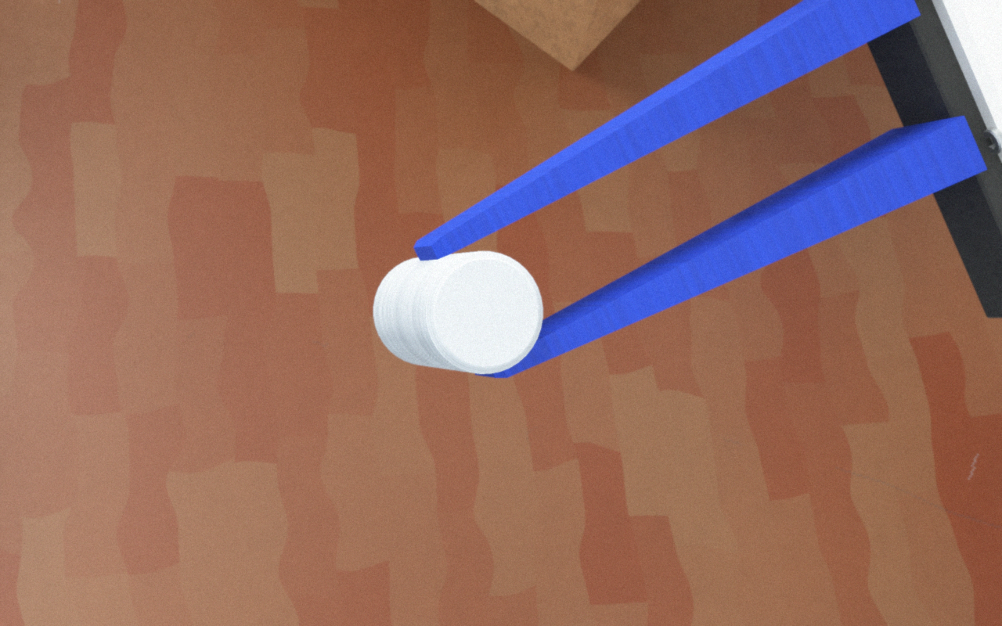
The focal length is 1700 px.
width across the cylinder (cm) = 1.9
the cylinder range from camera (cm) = 27
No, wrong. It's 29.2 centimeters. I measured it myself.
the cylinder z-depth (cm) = 29.2
